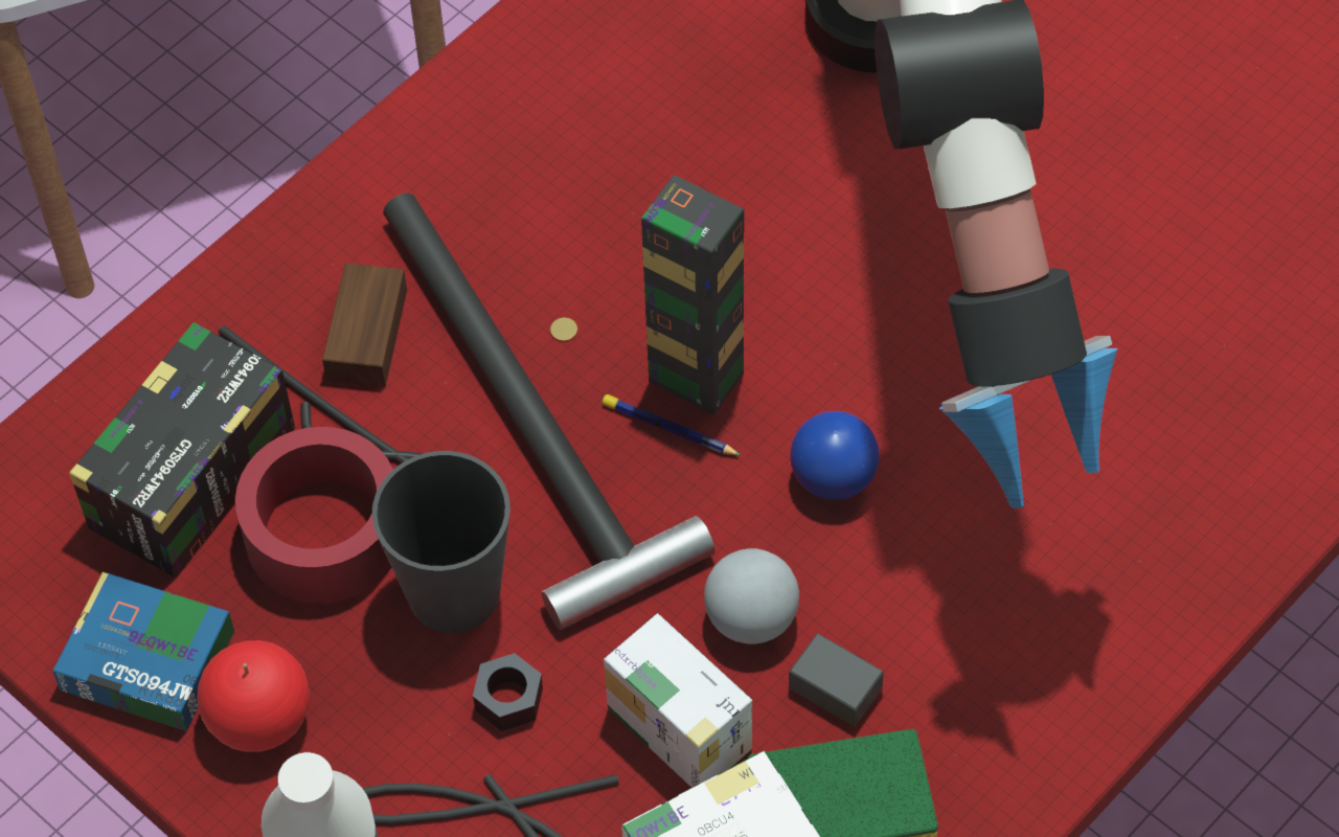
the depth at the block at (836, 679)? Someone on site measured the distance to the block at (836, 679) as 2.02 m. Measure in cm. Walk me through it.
Depth = 202.0 cm (given)
Answer: 202.0 cm
